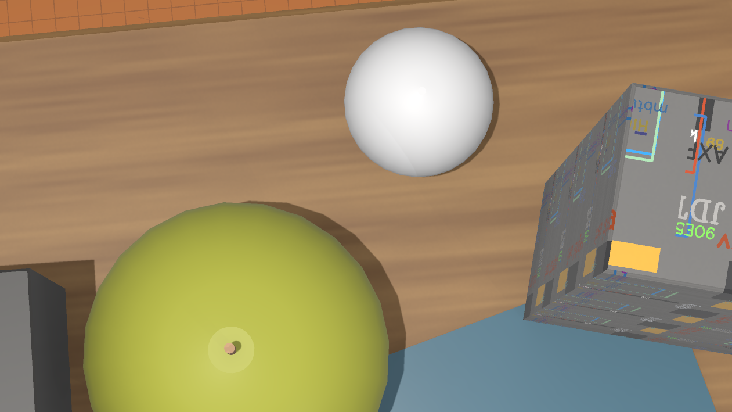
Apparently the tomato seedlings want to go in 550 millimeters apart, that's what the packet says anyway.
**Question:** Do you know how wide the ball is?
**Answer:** 39 millimeters

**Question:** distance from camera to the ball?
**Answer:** 588 millimeters

